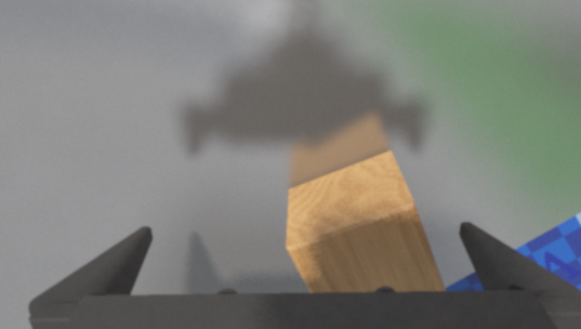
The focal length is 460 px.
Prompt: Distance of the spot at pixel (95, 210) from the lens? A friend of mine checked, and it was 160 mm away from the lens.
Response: 160 mm

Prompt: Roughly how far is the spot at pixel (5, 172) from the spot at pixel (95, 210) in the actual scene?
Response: Around 30 mm

